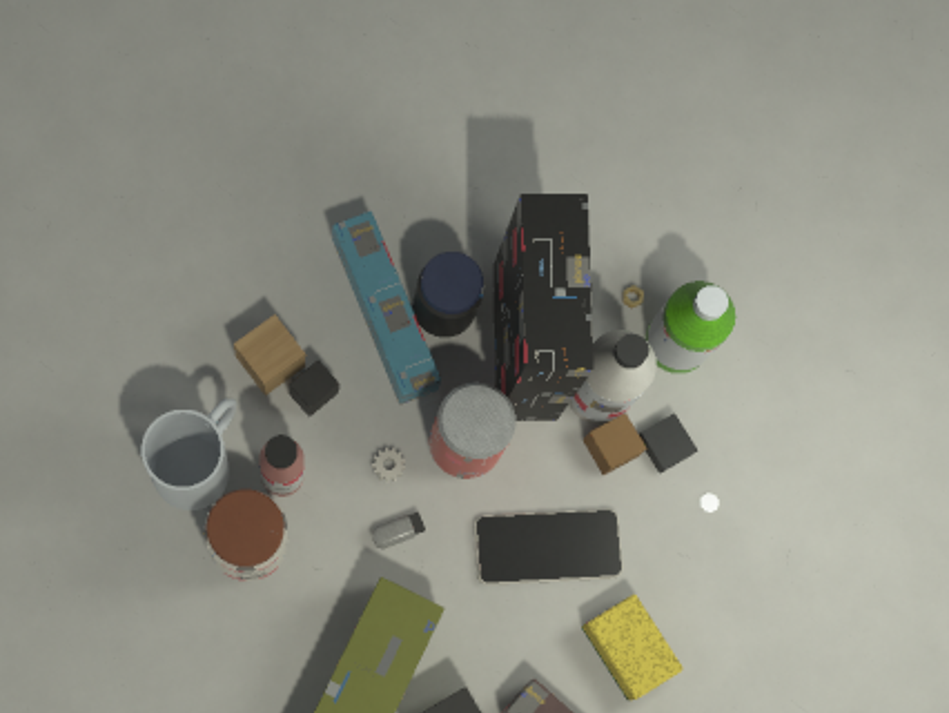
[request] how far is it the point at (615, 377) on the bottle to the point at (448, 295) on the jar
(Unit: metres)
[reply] ~0.18 m
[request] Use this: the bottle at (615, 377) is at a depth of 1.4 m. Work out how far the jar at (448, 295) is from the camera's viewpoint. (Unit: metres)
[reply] ~1.45 m
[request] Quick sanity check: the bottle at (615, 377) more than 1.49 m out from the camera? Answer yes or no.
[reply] no
